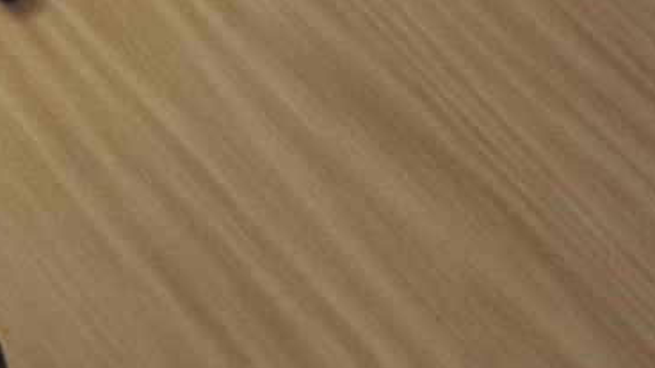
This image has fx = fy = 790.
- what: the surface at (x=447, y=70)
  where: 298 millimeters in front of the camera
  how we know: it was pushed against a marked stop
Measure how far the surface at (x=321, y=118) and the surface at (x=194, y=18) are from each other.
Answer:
59 millimeters
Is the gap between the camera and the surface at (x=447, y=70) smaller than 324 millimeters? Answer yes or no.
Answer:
yes
